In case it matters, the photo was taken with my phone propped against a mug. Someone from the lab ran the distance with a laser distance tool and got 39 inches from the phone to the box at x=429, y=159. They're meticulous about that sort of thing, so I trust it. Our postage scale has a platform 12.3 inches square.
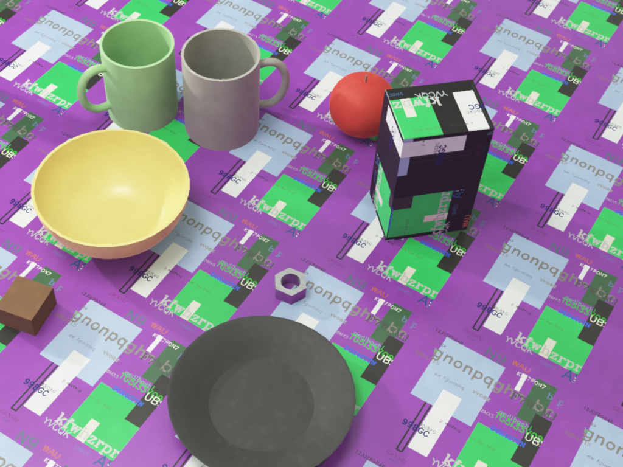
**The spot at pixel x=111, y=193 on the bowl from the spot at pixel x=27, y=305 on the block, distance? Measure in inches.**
Straight line: 6.7 inches.

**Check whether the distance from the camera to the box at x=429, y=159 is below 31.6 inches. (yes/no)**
no

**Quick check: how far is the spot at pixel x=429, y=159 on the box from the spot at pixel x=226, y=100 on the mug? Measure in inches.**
I get 9.1 inches.

